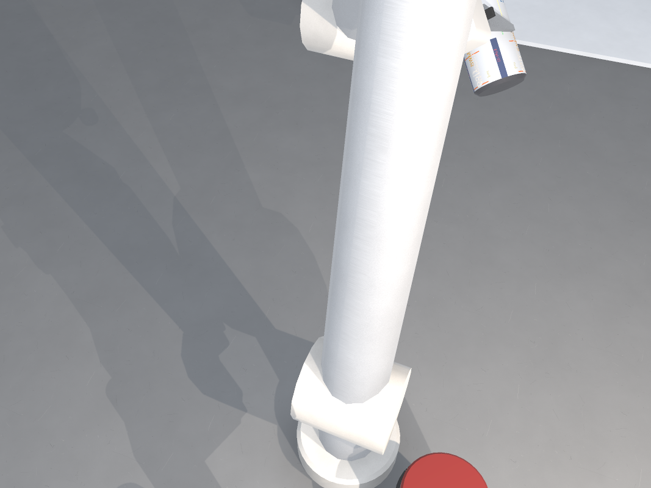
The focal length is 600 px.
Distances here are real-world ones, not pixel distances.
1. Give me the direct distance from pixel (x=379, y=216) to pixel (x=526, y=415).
15.9 inches
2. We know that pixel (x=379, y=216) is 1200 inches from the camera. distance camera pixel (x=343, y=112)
41 inches
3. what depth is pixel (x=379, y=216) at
About 15.4 inches, going by the photo. Is 1200 inches a typo?
